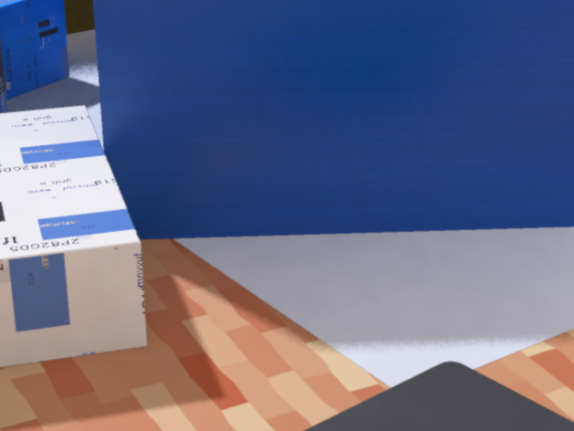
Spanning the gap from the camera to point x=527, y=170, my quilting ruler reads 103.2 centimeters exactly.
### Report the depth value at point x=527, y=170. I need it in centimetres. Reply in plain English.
It's 103.2 centimeters away.

